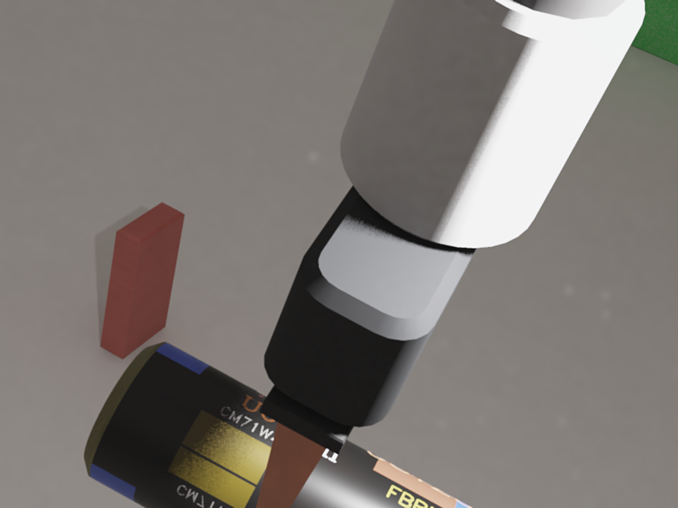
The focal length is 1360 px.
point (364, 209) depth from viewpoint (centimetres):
35
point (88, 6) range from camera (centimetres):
276
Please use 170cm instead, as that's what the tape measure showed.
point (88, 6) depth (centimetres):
170
